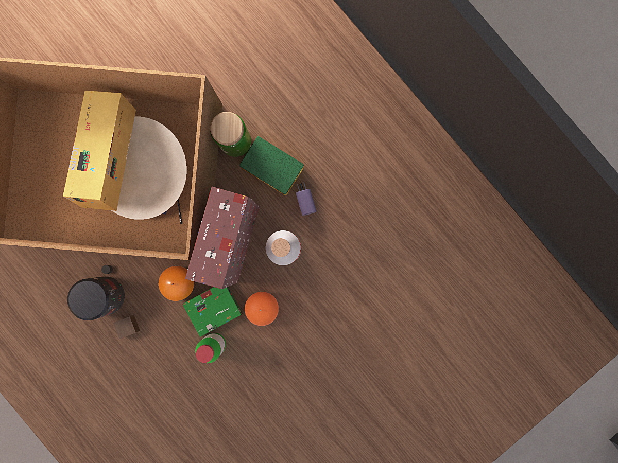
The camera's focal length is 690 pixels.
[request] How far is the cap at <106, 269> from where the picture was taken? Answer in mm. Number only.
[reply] 1300
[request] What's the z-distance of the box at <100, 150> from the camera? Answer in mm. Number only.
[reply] 1173
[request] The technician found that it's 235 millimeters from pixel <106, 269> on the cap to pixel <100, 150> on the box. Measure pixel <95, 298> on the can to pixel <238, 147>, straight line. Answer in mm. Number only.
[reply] 350
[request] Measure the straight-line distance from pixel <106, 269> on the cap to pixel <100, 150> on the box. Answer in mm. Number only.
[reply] 235
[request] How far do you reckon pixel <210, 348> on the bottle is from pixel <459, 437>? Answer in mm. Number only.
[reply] 487
